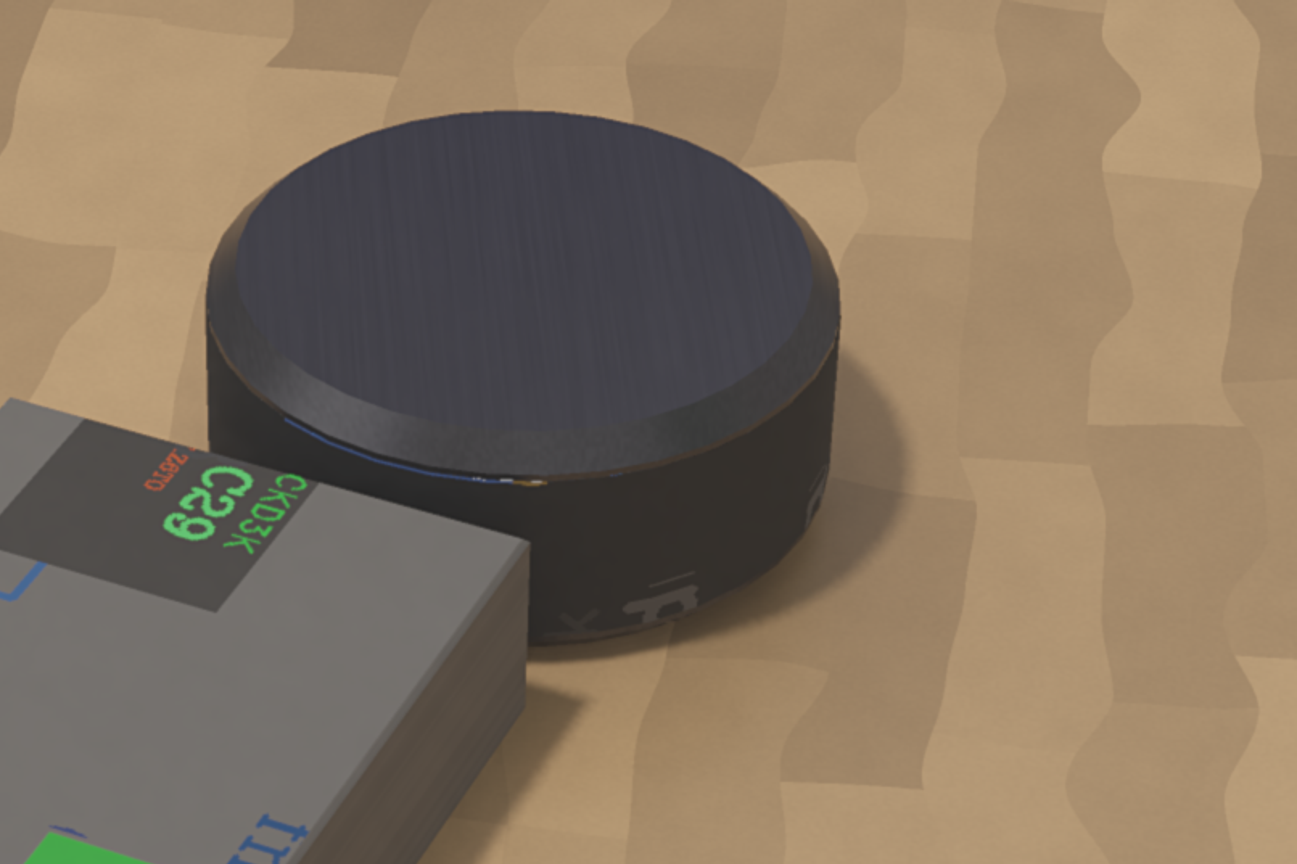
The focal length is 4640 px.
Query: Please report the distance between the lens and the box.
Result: 54.9cm
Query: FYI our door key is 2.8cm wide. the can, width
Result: 8.7cm
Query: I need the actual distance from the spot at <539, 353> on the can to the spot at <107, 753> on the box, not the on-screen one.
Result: 9.1cm
